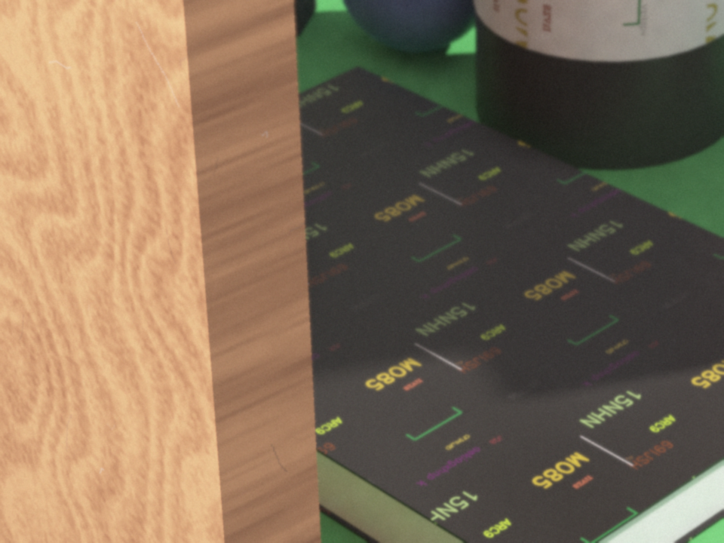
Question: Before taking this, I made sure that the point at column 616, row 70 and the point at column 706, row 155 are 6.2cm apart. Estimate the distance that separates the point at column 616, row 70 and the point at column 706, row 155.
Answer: 6.2cm

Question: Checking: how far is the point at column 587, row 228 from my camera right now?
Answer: 95.4cm

